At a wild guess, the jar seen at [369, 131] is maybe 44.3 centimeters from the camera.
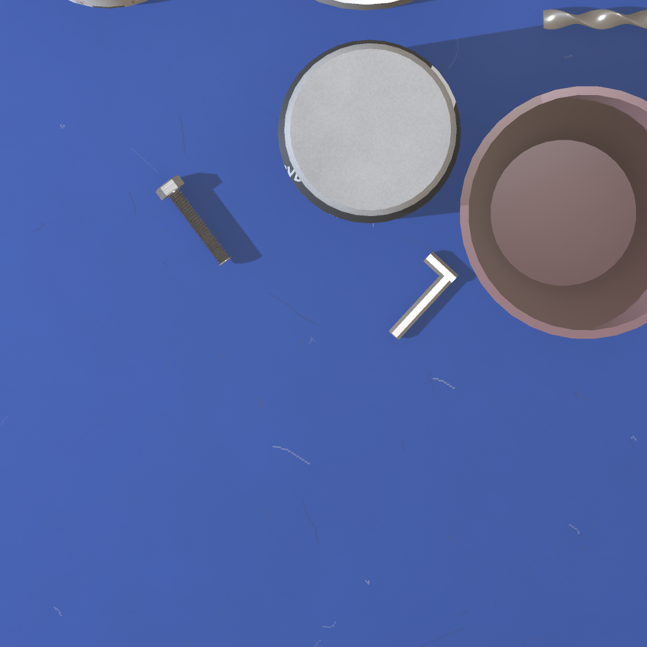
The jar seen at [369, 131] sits 77.8 centimeters from the camera.
